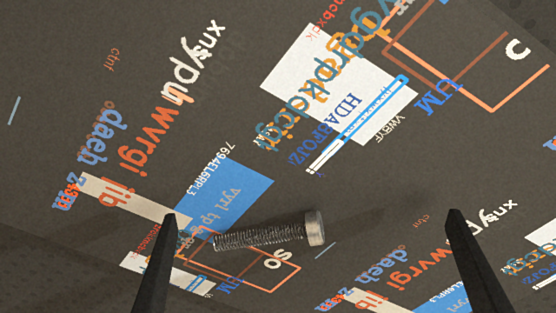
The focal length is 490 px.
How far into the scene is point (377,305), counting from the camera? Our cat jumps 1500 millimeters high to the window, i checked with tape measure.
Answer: 202 millimeters.
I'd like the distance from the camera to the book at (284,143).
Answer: About 144 millimeters.
